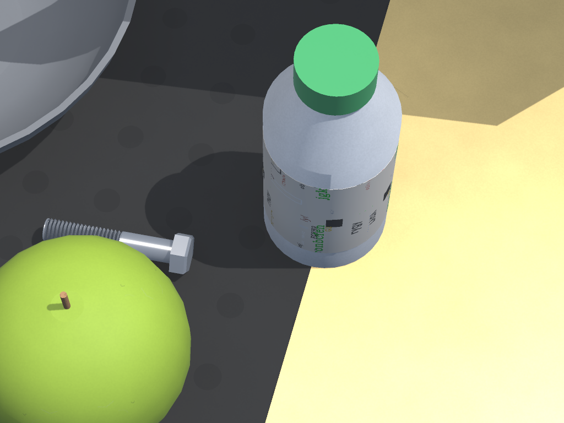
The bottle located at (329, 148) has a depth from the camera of 518 mm.
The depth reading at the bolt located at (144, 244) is 590 mm.
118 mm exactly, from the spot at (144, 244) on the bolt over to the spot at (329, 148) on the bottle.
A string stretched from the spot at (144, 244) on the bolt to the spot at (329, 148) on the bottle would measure 118 mm.
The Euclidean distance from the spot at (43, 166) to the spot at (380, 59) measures 171 mm.
